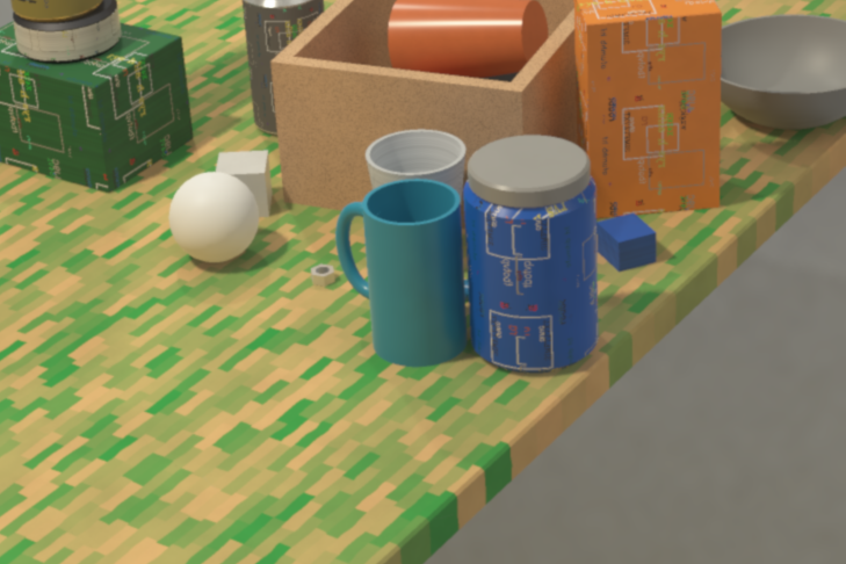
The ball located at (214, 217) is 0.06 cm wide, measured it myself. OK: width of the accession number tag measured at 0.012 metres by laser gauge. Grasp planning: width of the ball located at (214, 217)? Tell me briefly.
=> It looks closer to 0.06 metres, so I'd double-check that 0.06 cm.
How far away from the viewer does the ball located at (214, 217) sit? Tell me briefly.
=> Maybe 1.59 metres.
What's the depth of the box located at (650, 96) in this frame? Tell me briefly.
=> 1.59 metres from the camera.
